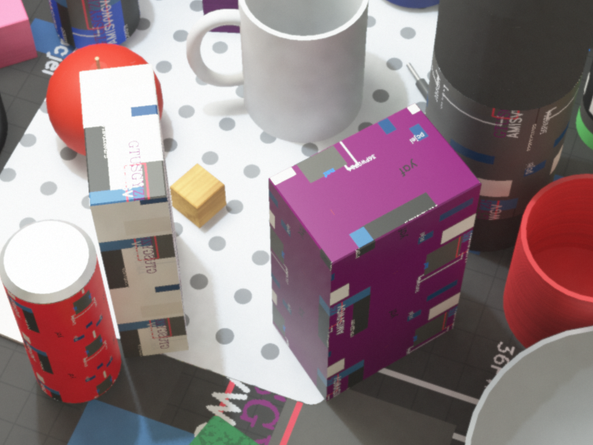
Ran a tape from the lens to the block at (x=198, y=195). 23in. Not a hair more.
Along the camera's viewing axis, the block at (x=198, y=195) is 23in out.
